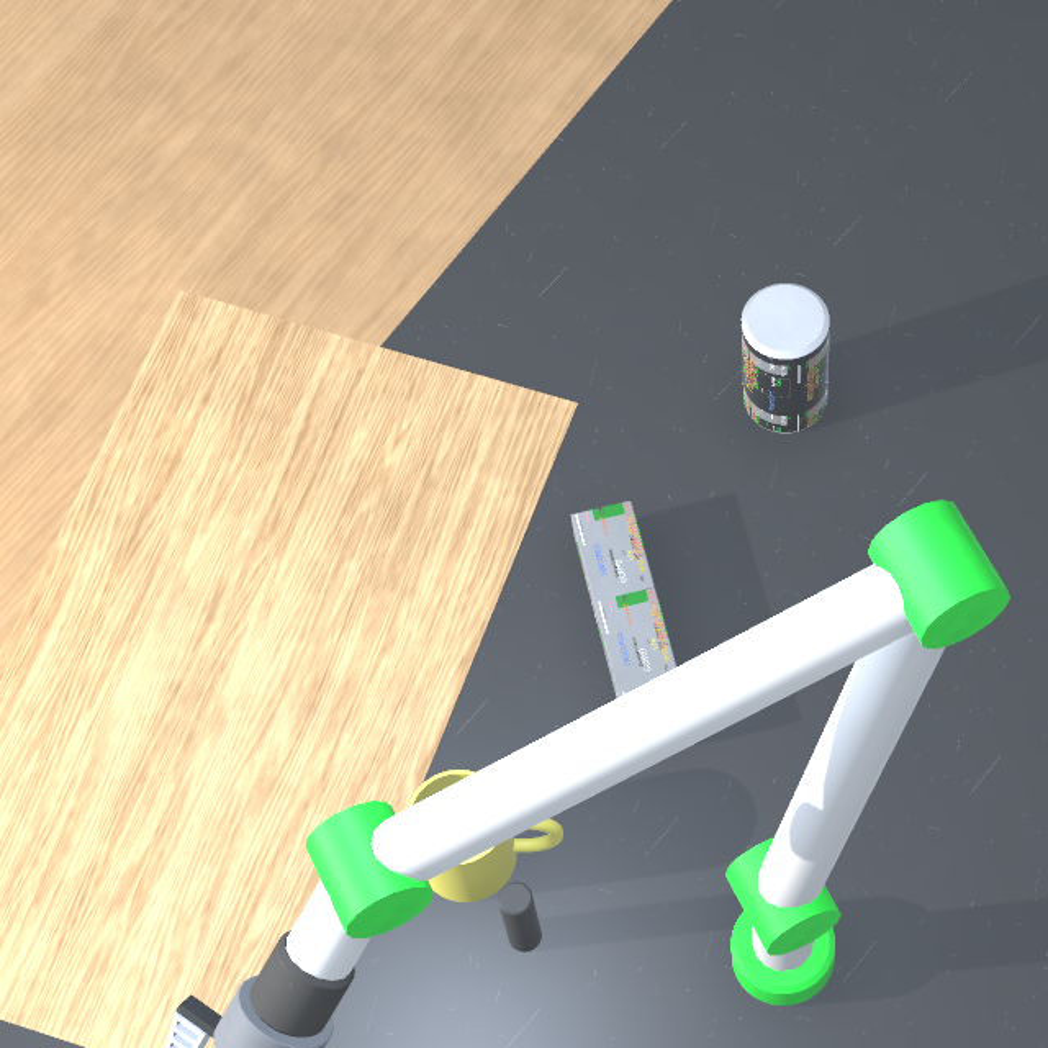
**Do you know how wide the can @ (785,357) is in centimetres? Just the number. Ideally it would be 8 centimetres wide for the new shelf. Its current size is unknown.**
6

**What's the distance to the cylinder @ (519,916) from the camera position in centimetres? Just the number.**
191

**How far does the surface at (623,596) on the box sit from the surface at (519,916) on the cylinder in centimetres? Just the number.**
27

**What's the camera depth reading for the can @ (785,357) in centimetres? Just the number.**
206

